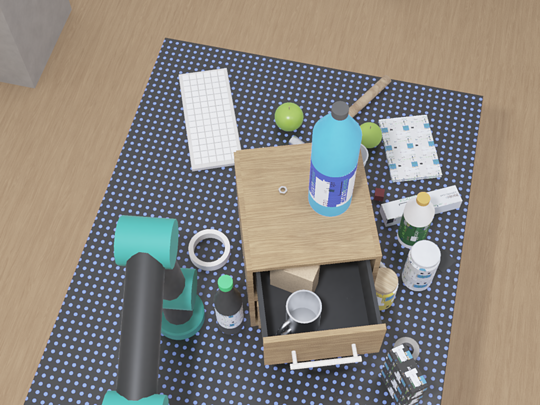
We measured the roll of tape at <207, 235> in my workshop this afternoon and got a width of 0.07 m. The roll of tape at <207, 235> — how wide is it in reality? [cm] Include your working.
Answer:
Actual size: about 7.0 cm (your figure)
No estimate is needed, so the answer is 7.0 cm.
